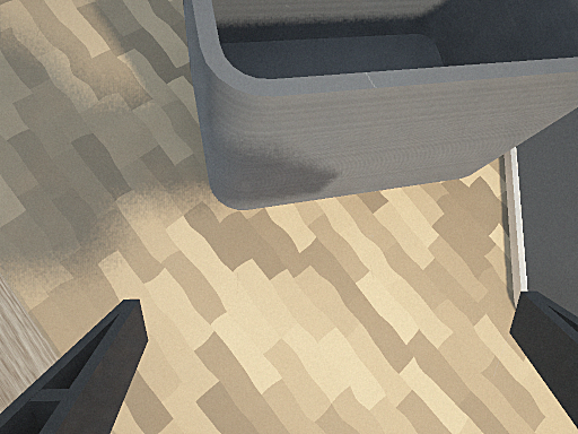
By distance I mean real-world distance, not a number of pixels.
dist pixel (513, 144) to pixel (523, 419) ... 0.12 m.
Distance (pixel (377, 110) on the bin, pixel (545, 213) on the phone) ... 0.135 m.
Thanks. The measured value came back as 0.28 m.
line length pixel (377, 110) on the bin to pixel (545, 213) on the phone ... 0.28 m.
